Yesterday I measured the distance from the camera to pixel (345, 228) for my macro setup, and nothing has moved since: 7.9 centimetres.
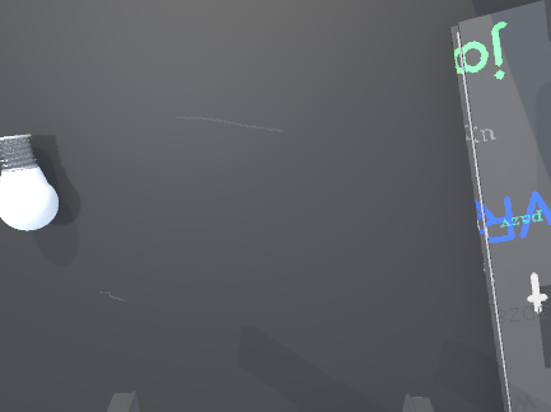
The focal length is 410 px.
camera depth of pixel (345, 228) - 7.9 centimetres.
